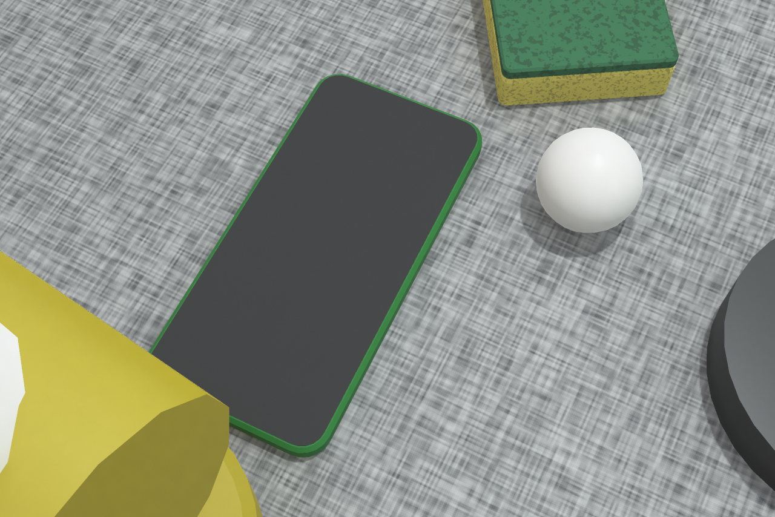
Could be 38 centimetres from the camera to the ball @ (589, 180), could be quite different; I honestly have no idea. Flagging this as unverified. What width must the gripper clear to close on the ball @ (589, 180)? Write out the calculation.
Depth ~ 38.8 cm
Opposite edges: (536, 180), (642, 180)
Size in pixels = 642 - 536 = 106 px
Focal length ~ 1050 px
Real size = depth * size in pixels / focal length = 38.8 * 106 / 1050 = 3.9 cm
